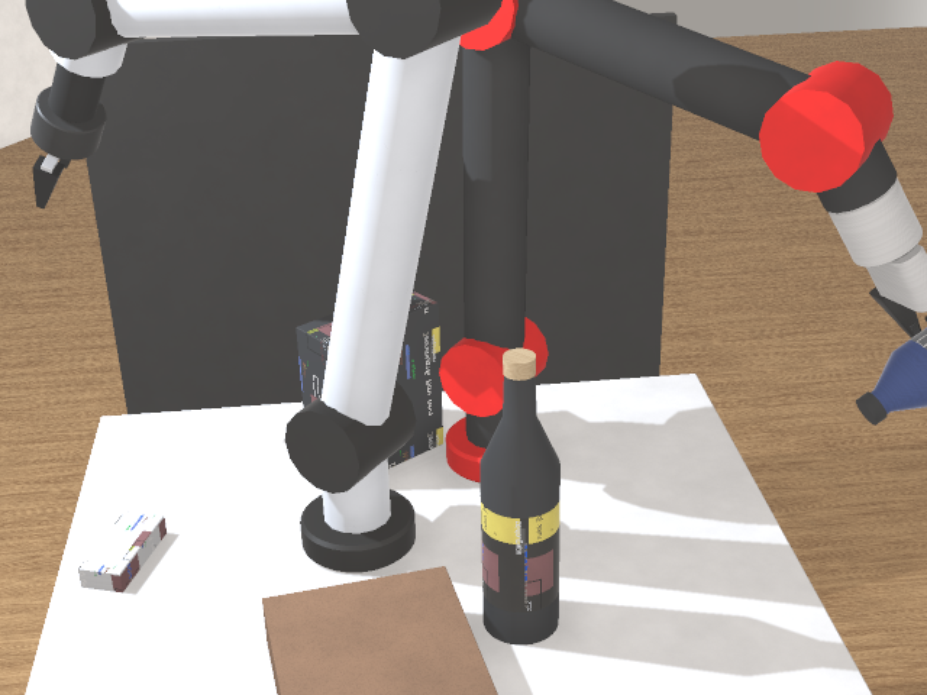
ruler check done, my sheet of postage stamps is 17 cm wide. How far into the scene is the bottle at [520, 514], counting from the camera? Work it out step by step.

Physical size ~ 7.3 cm
Opposite edges: (481, 497), (559, 497)
Apparent size = 559 - 481 = 78 px
Focal length ~ 1330 px
Distance = focal length * physical size / apparent size = 1330 * 7.3 / 78 = 124.5 cm
